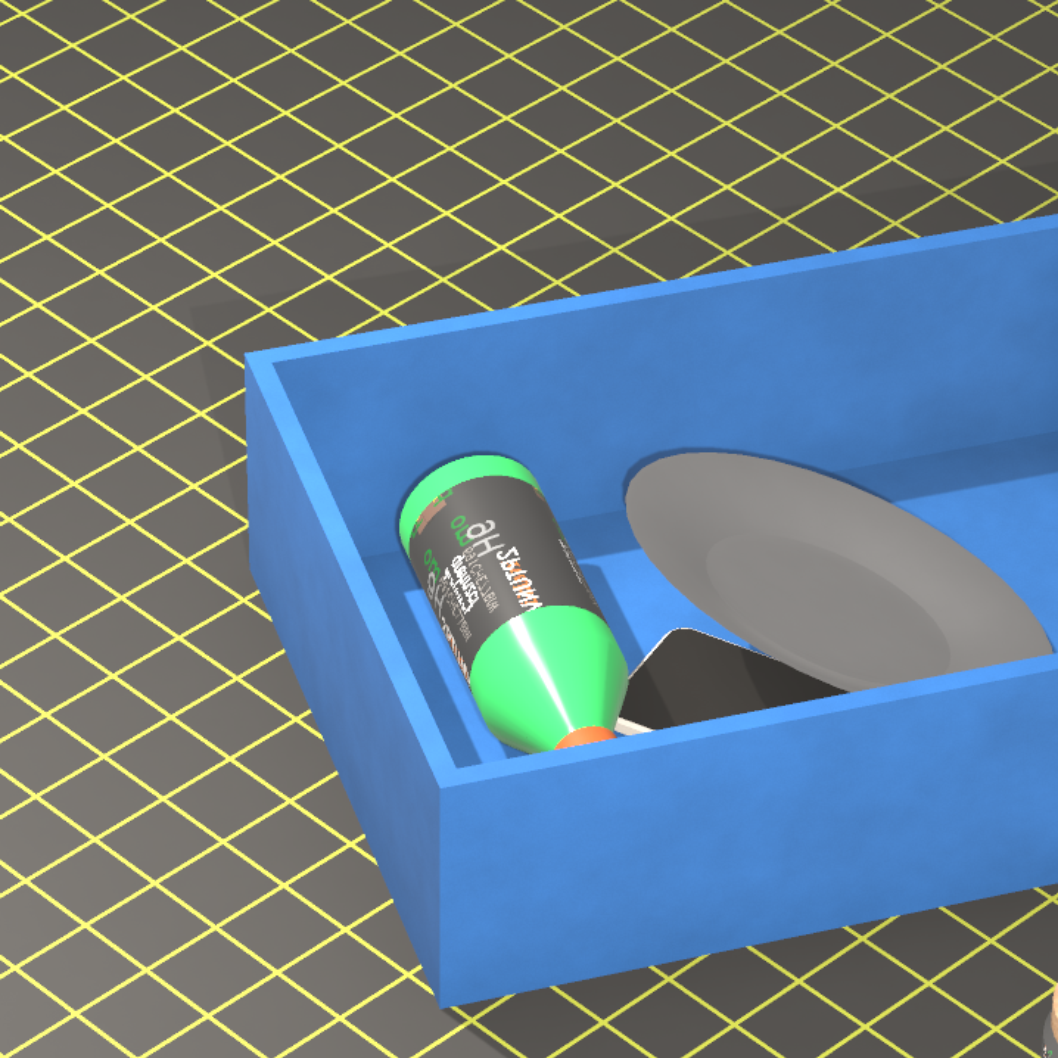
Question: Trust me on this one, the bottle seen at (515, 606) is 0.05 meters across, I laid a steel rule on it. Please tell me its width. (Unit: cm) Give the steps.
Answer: Real size ≈ 5.0 cm (as stated)
So the width is 5.0 cm.
